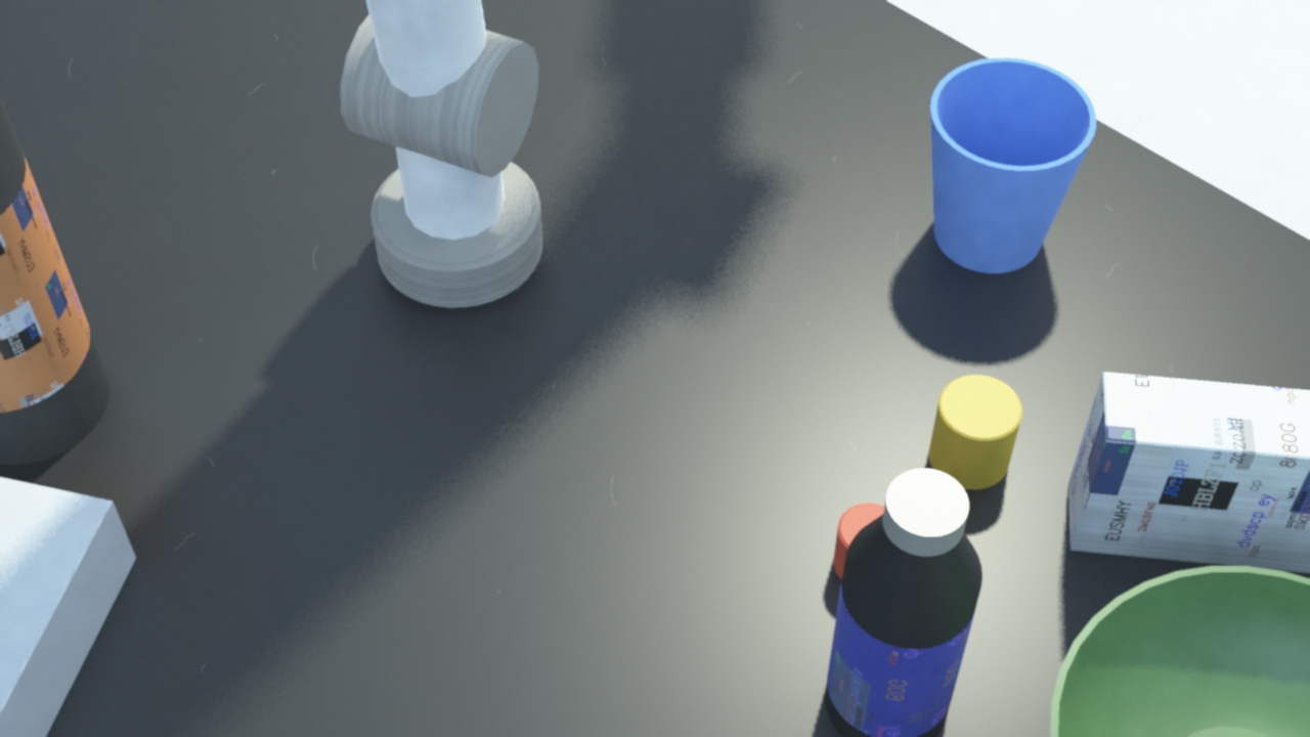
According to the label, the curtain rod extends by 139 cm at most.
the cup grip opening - 7 cm.
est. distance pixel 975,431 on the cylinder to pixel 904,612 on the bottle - 16 cm.
